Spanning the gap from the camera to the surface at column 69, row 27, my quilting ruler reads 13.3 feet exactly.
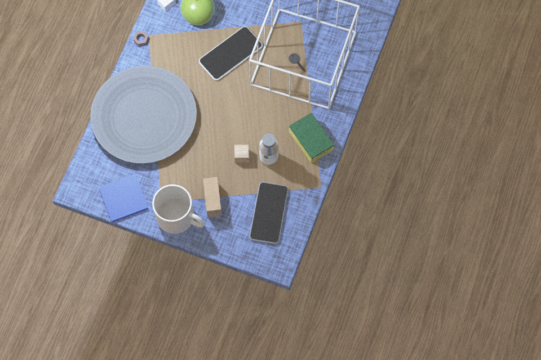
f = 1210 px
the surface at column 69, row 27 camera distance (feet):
13.3
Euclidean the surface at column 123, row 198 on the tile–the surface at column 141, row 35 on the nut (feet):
1.5
